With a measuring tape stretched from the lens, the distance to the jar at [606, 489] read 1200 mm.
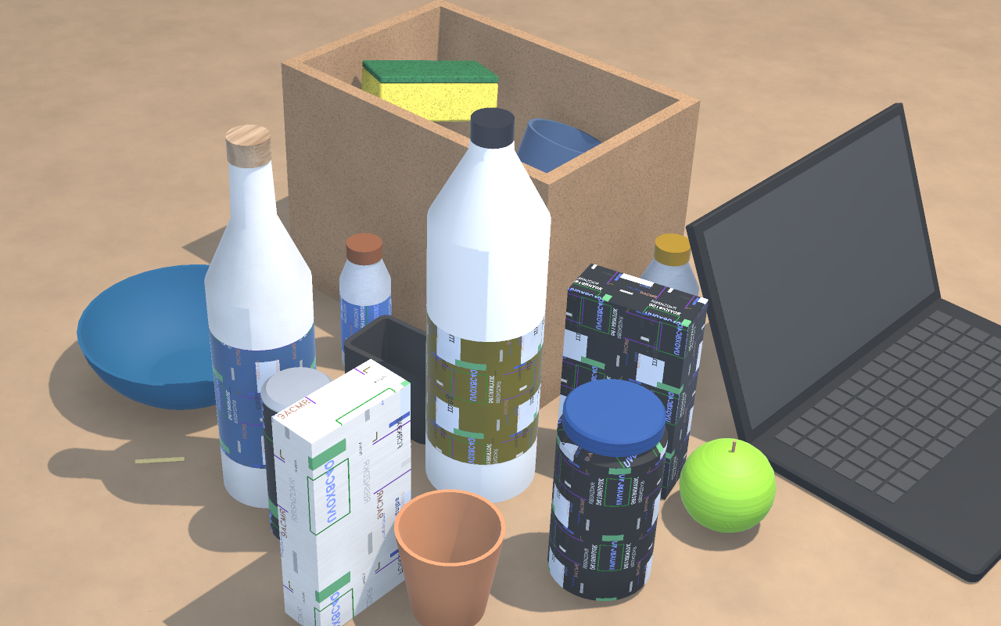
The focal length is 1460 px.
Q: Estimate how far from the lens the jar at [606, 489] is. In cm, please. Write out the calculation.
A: Depth ≈ 120.0 cm, as given
There's nothing to calculate: the depth is 120.0 cm.
